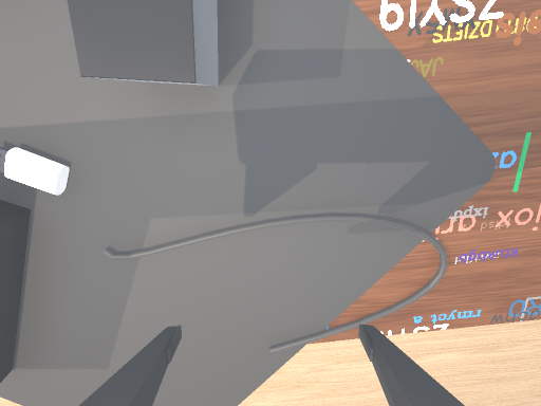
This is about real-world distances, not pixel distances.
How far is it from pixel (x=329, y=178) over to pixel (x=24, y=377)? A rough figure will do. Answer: 31 cm.
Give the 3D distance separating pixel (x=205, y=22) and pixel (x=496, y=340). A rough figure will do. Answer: 152 cm.
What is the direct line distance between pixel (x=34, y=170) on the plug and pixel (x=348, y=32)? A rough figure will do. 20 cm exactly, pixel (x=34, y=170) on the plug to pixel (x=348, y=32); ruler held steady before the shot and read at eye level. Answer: 20 cm.
